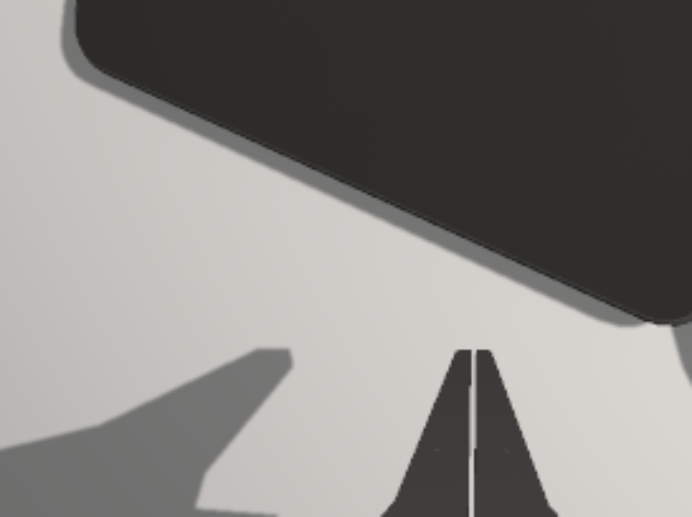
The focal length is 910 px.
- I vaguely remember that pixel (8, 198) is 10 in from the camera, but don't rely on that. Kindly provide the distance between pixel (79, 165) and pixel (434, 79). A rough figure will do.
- 4 in
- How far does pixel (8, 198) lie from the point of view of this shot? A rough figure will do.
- 9 in
